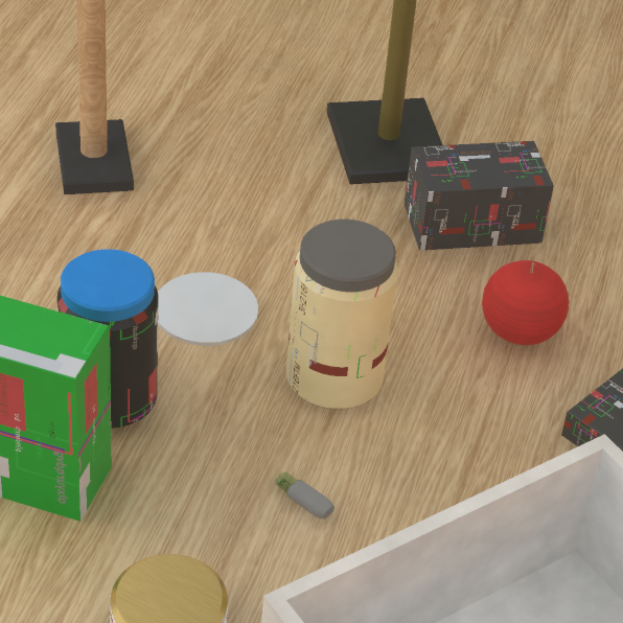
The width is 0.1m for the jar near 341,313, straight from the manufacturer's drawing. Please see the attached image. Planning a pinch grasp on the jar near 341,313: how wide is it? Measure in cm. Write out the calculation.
True size ≈ 10.0 cm (from the question)
No estimate is needed, so the answer is 10.0 cm.
